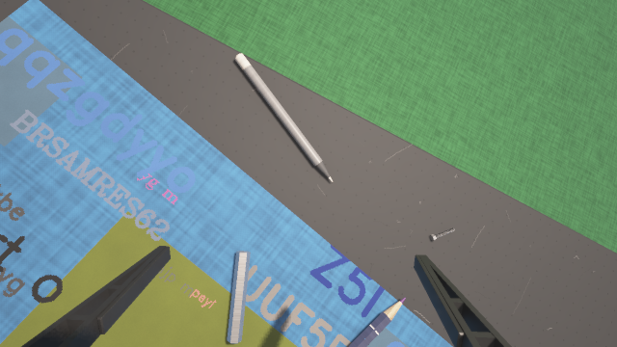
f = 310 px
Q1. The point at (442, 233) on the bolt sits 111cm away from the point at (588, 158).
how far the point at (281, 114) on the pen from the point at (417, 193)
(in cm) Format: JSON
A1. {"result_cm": 10.6}

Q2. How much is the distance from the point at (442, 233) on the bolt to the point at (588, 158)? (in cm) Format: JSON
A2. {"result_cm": 111}

